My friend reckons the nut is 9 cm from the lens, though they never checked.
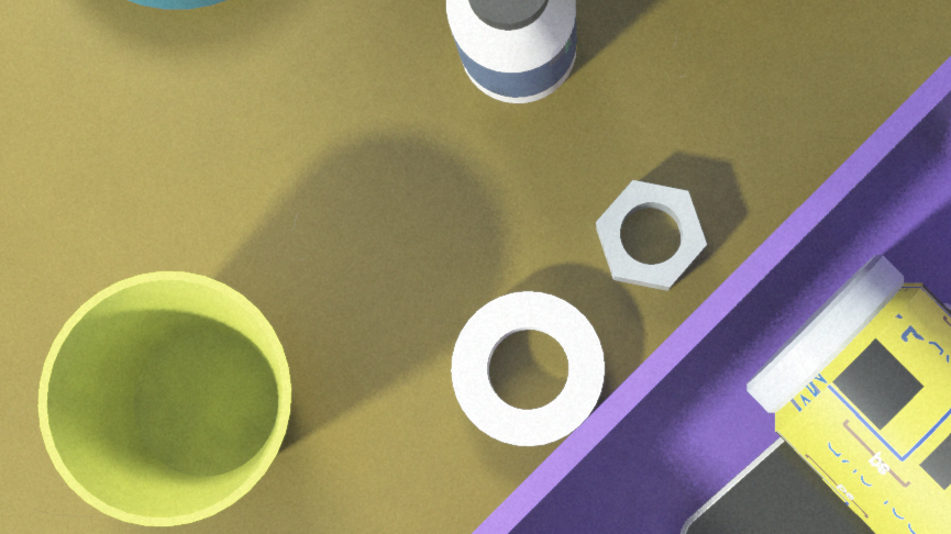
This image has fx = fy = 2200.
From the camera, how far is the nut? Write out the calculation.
Physical size ≈ 4.4 cm
Endpoints: (613, 277), (688, 192)
Size in the image = √((688 − 613)² + (277 − 192)²) = 113 px
Distance = focal length × physical size ÷ size in the image = 2200 × 4.4 ÷ 113 = 85.7 cm
